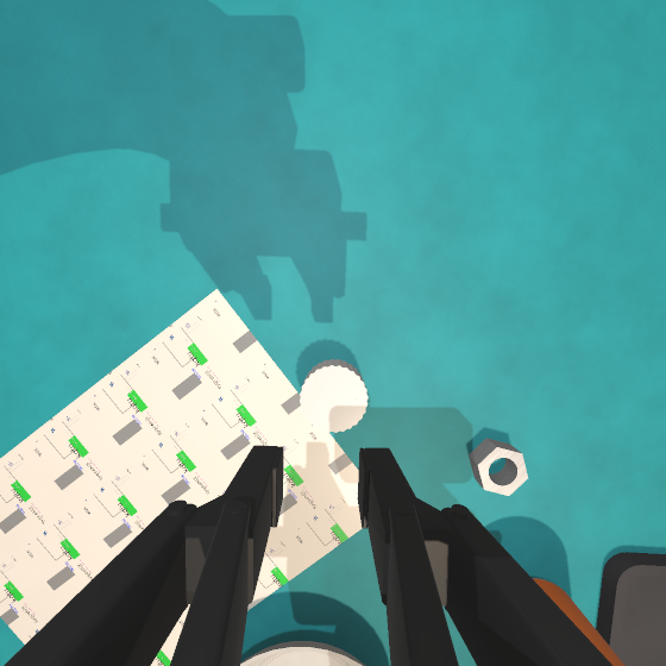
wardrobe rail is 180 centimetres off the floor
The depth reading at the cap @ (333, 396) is 22.5 centimetres.
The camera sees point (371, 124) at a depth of 23.9 centimetres.
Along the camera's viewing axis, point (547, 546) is 26 centimetres out.
